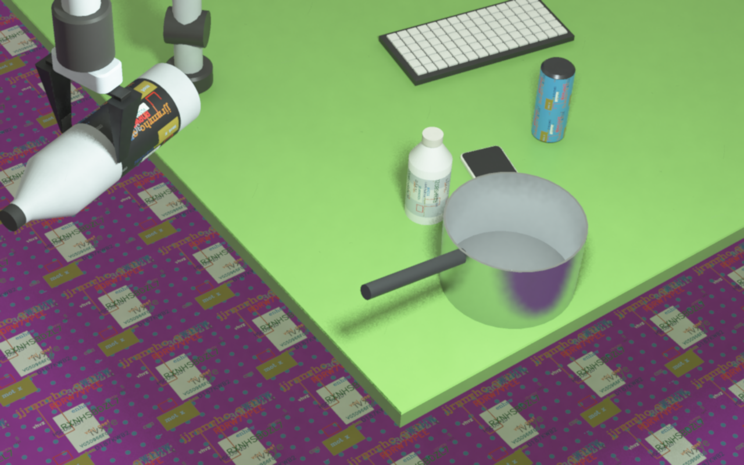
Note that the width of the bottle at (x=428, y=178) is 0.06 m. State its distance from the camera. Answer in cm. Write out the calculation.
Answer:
True span = 6.0 cm, as given
Endpoints: (407, 174), (450, 177)
Span in pixels = √((450 - 407)² + (177 - 174)²) = 43 px
Focal length ≈ 1650 px
Depth = focal length · true span / span in pixels = 1650 · 6.0 / 43 = 230.2 cm
